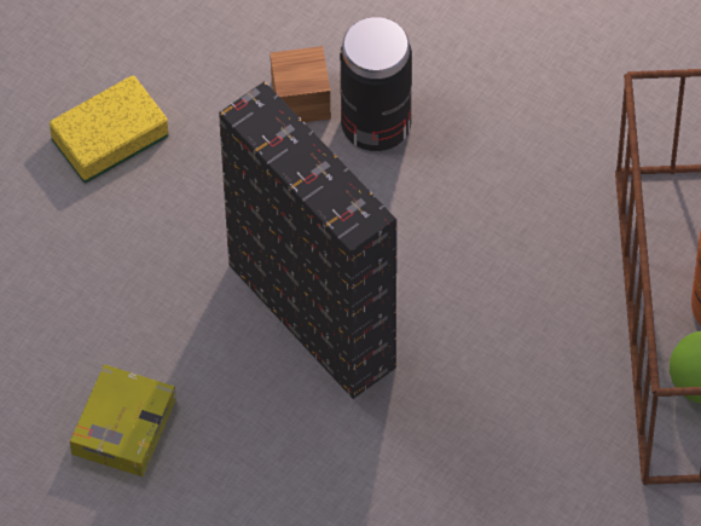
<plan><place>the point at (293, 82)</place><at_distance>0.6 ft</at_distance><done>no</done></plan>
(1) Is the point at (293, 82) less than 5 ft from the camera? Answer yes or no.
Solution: no
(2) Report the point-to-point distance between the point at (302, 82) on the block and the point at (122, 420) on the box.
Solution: 1.4 ft
